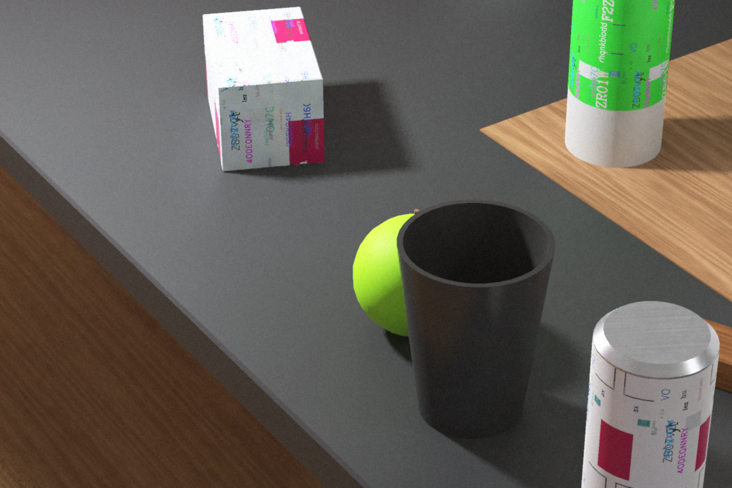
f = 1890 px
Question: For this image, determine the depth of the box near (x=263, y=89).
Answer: About 1.137 metres.

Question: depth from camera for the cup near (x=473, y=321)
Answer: About 0.898 metres.

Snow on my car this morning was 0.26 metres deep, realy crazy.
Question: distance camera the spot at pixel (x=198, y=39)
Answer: About 1.311 metres.

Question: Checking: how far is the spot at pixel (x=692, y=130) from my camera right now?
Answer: About 1.201 metres.

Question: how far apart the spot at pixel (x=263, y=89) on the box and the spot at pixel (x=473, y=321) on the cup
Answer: About 0.295 metres.

